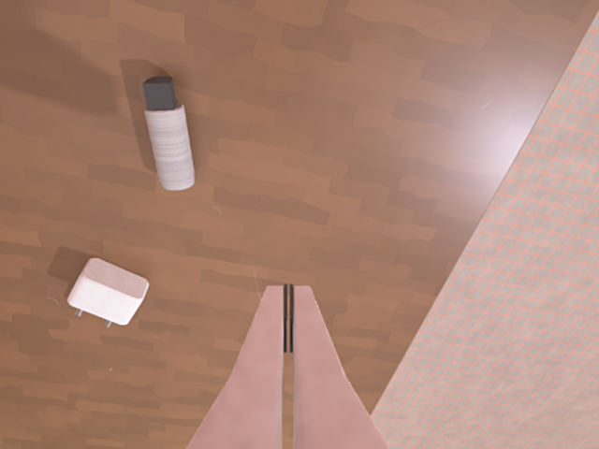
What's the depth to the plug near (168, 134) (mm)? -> 201 millimeters
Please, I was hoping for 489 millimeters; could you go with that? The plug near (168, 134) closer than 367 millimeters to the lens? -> yes
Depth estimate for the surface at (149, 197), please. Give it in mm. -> 238 millimeters
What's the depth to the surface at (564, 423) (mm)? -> 1845 millimeters
